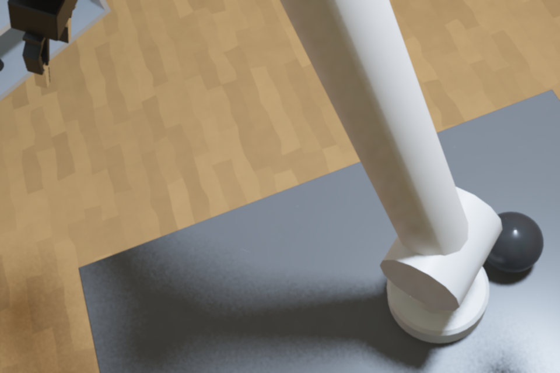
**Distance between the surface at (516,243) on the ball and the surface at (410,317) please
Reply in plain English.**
Just about 0.135m.

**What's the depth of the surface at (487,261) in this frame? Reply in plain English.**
Close to 0.788m.

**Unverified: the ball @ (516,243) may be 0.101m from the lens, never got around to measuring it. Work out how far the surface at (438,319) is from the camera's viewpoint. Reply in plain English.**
0.754m or so.

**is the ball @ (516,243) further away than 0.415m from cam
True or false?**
True.

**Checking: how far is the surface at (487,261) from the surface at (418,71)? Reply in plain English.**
Straight line: 1.326m.

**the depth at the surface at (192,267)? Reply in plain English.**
It's roughly 0.867m from the lens.

